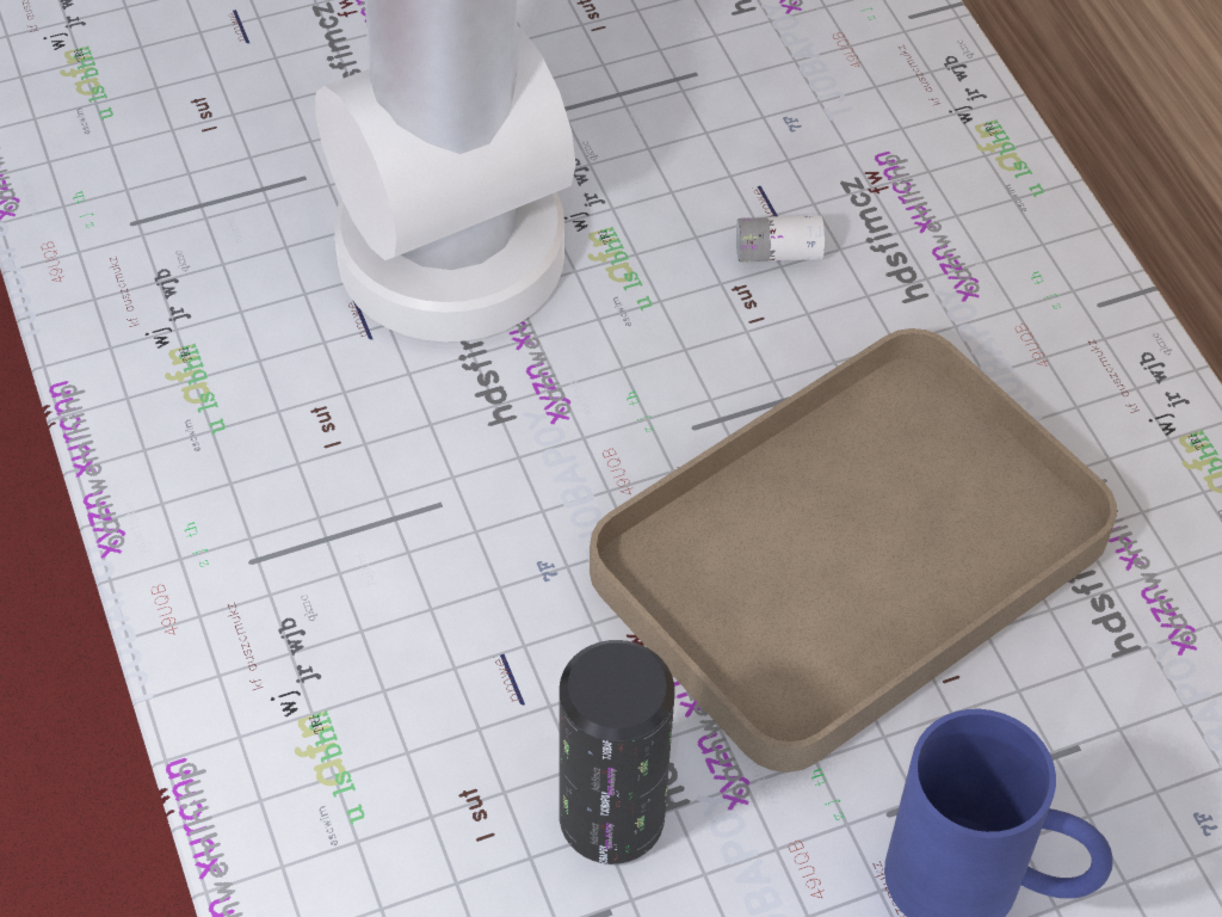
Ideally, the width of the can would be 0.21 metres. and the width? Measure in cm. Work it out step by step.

Depth ≈ 107.3 cm
Edges: (559, 752), (670, 752)
Size in pixels = 670 - 559 = 111 px
Focal length ≈ 2310 px
True size = depth * size in pixels / focal length = 107.3 * 111 / 2310 = 5.2 cm
